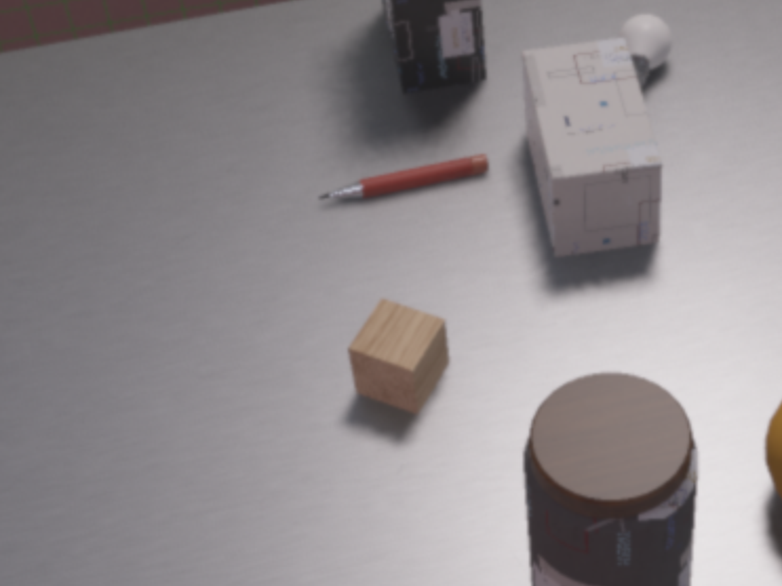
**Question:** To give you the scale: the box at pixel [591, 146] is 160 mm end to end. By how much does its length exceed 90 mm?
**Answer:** 70 mm

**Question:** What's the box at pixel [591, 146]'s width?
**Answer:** Around 87 mm

